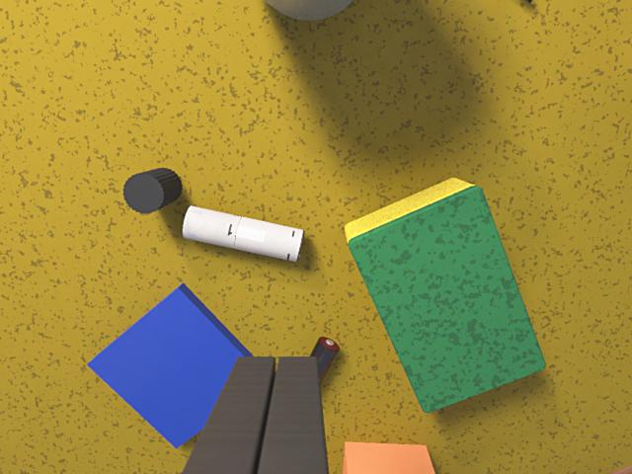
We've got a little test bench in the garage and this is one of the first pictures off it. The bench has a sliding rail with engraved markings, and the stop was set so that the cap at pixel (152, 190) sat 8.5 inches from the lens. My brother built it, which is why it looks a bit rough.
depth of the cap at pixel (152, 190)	8.5 inches
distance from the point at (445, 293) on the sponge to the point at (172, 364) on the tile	6.5 inches
